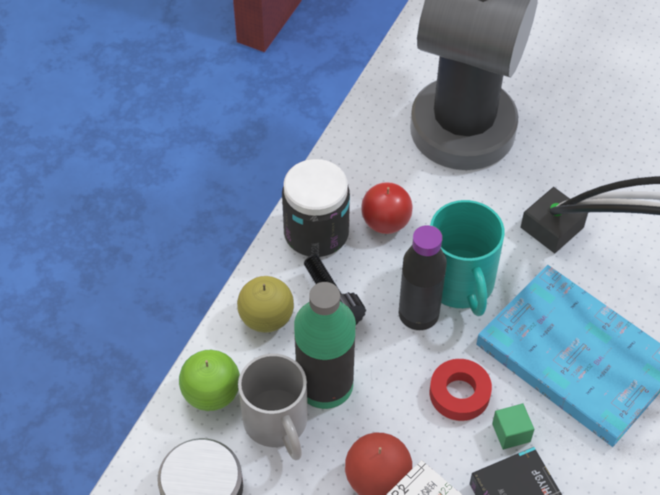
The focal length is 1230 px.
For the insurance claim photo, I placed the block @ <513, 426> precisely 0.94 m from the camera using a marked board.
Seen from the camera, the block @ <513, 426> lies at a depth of 0.94 m.
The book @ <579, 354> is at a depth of 0.98 m.
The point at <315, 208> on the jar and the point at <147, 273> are 0.69 m apart.
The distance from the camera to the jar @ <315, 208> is 1 m.
